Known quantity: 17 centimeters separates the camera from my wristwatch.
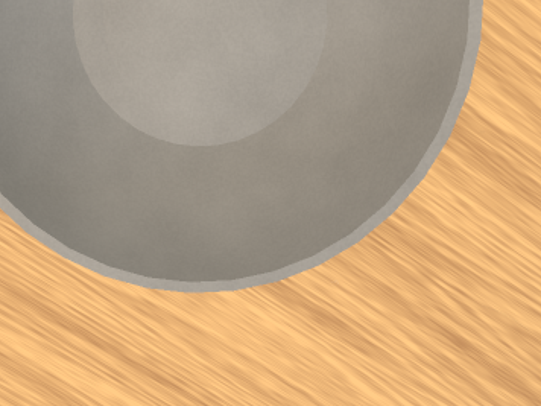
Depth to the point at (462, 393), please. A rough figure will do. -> about 26 centimeters
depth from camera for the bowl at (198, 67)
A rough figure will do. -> about 22 centimeters
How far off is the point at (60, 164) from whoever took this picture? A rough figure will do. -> about 21 centimeters
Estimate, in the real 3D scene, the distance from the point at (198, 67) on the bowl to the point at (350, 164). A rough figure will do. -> about 5 centimeters
